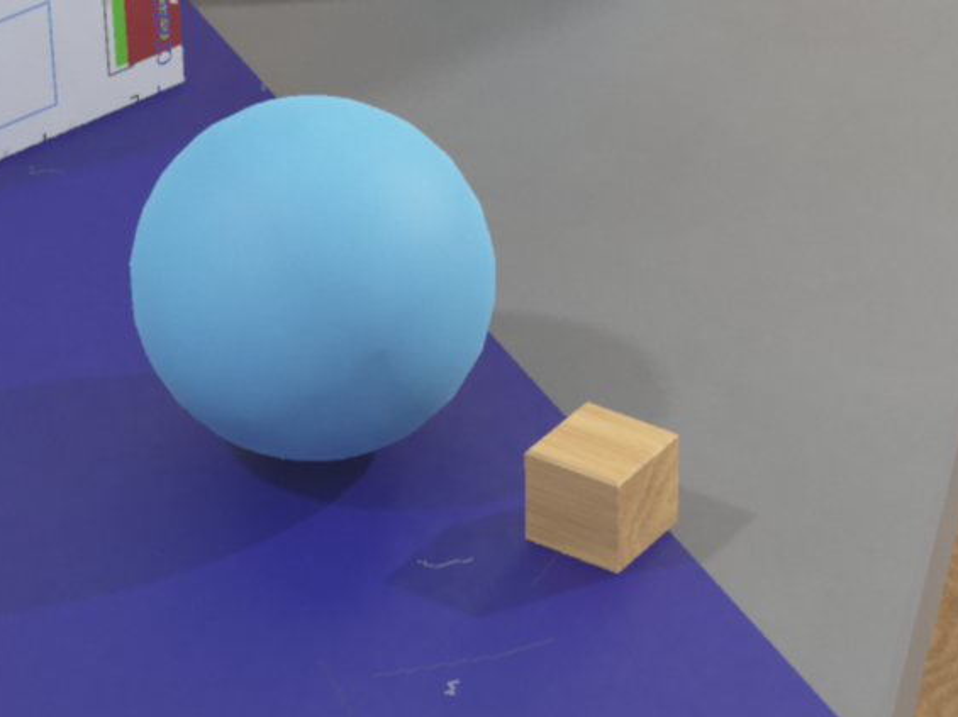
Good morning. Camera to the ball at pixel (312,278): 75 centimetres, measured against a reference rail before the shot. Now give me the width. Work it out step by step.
Distance from the camera ≈ 75.0 cm, as given
Edge pixels: (131, 277), (494, 277)
Size in the image = 494 - 131 = 363 px
Focal length ≈ 4470 px
Actual size = distance from the camera × size in the image / focal length = 75.0 × 363 / 4470 = 6.1 cm
